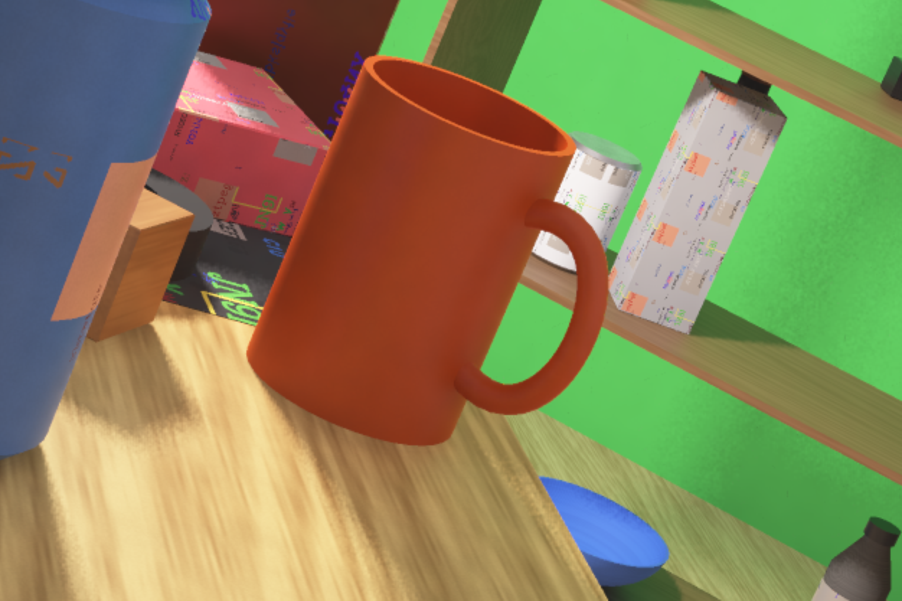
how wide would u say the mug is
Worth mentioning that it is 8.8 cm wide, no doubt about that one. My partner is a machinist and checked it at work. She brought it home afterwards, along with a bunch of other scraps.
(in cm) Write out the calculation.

True span ≈ 8.8 cm (given)
No estimate is needed, so the answer is 8.8 cm.
